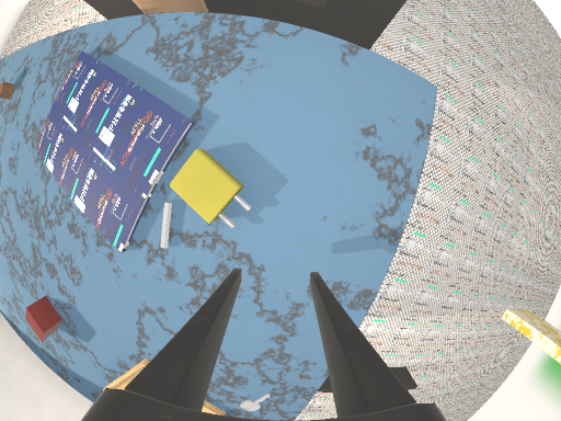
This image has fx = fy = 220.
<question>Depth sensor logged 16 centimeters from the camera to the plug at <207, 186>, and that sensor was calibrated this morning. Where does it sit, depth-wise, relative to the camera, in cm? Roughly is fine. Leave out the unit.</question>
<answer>16</answer>
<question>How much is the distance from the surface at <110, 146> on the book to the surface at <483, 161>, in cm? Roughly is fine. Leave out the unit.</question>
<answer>167</answer>
